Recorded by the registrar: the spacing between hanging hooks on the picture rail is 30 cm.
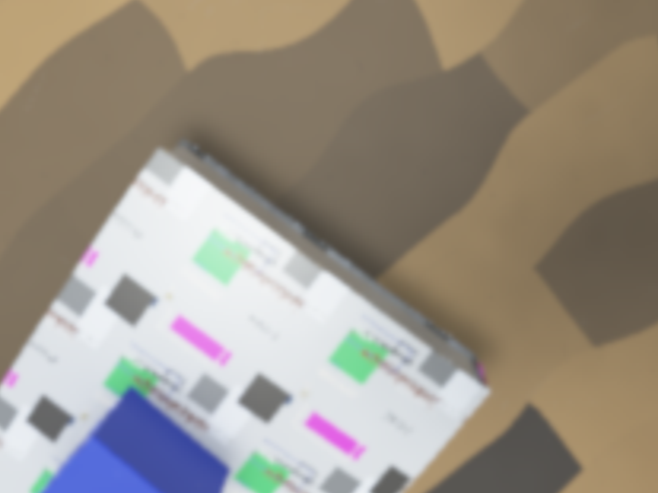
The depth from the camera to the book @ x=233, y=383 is 29.5 cm.
